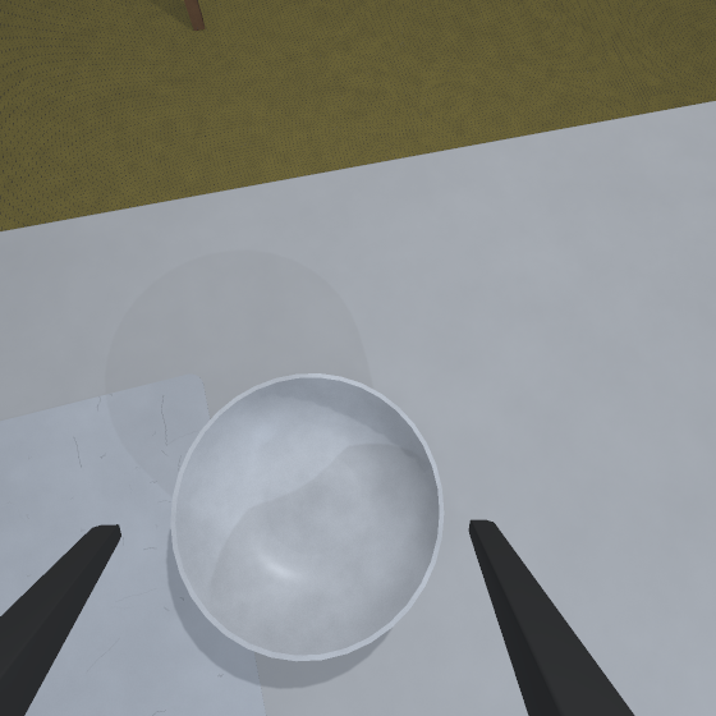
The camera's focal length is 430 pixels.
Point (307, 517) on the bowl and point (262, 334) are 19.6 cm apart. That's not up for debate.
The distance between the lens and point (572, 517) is 43.7 cm.
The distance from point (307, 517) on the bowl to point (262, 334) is 19.6 cm.
